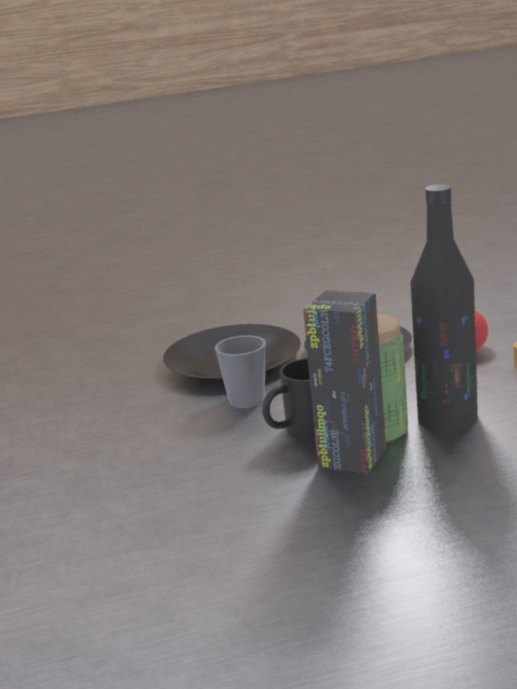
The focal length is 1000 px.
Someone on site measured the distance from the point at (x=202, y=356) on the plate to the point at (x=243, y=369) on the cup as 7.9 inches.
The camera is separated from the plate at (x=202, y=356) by 55.6 inches.
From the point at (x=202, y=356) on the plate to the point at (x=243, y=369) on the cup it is 7.9 inches.
